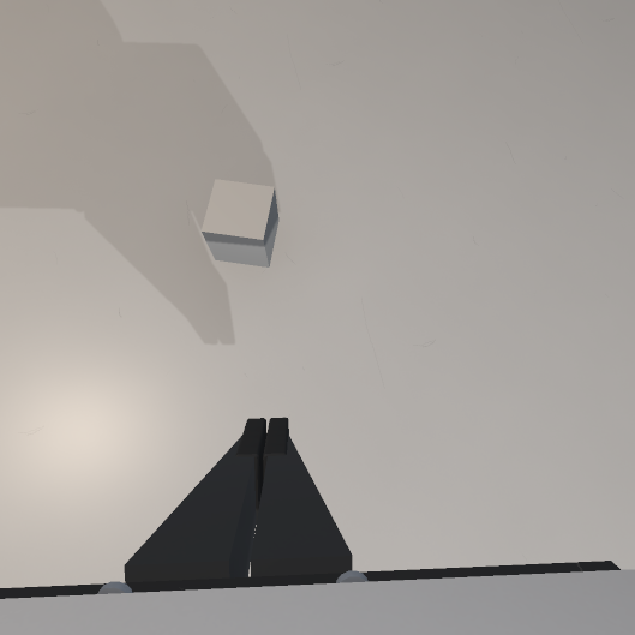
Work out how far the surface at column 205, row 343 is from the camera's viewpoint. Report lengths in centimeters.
Roughly 18.6 cm.

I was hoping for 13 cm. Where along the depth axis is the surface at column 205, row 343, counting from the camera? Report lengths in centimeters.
About 18.6 cm.

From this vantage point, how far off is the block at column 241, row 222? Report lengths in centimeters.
About 17.5 cm from the camera.

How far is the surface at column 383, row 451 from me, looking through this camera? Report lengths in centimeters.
About 17.2 cm from the camera.

